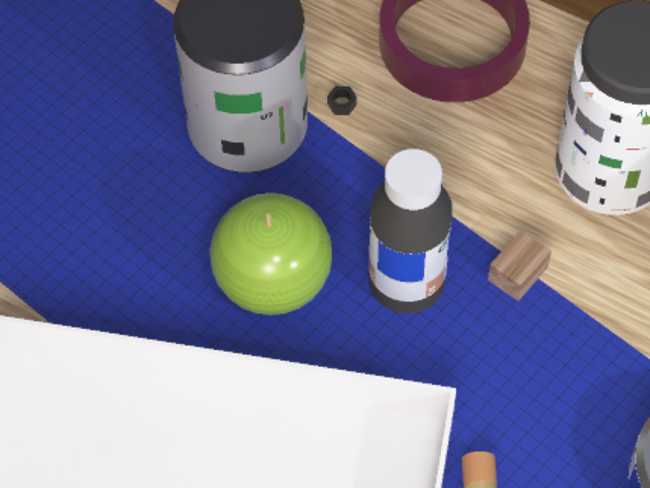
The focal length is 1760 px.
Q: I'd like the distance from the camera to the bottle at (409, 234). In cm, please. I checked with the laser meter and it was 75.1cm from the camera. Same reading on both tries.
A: 75.1
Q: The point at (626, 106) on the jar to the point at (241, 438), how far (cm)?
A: 22.2
